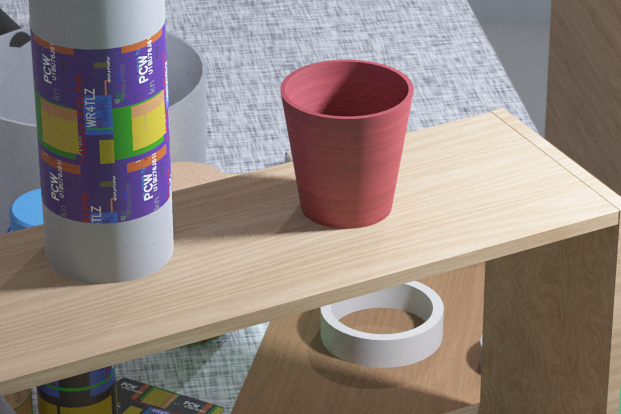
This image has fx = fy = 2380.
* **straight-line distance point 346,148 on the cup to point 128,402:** 38 cm
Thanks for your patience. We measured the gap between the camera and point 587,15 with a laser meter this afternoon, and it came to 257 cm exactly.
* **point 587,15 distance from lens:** 257 cm
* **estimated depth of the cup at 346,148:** 140 cm
